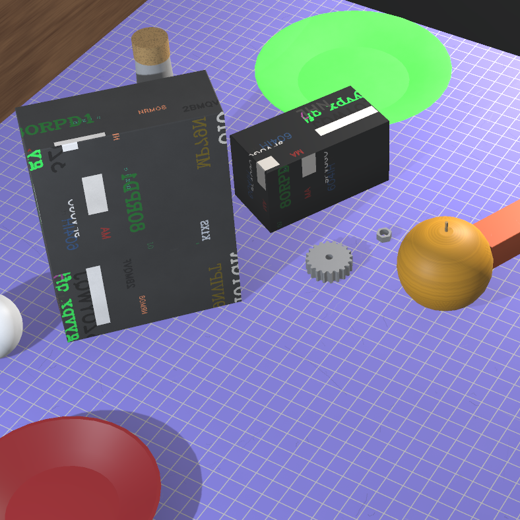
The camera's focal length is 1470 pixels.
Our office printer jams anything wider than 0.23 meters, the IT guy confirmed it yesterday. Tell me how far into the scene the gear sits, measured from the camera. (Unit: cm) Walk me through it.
Actual span ≈ 4.2 cm
Opposite edges: (305, 262), (352, 262)
Apparent span = 352 − 305 = 47 px
Distance = focal length × actual span / apparent span = 1470 × 4.2 / 47 = 131.4 cm
